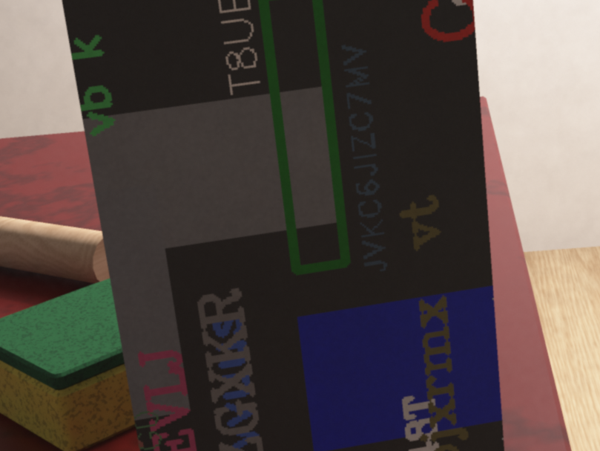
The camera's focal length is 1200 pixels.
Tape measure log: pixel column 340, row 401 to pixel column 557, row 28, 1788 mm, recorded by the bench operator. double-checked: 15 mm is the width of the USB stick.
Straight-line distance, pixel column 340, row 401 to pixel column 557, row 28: 1788 mm.
